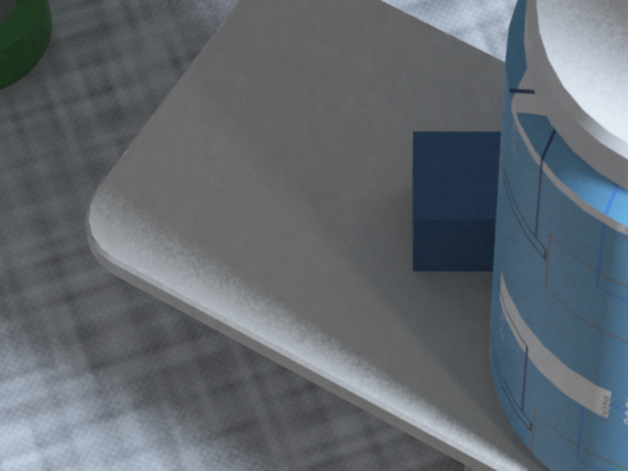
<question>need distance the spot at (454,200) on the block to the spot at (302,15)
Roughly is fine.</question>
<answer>Roughly 8 centimetres.</answer>
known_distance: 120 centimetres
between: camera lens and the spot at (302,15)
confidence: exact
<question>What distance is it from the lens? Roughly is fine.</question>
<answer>120 centimetres.</answer>
